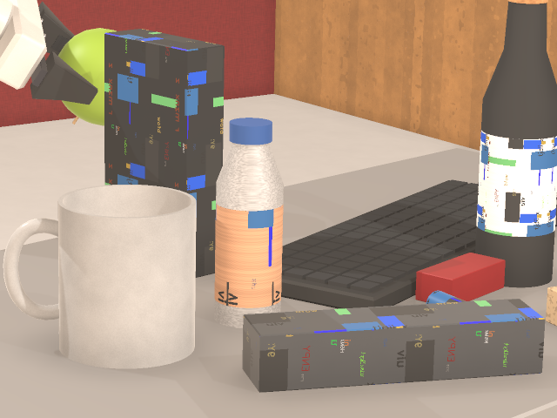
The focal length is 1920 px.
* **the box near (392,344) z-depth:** 123 cm
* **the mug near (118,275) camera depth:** 124 cm
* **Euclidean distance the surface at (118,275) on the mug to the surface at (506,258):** 35 cm
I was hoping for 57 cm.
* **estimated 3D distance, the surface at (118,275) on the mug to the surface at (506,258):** 35 cm
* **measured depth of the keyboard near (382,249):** 149 cm
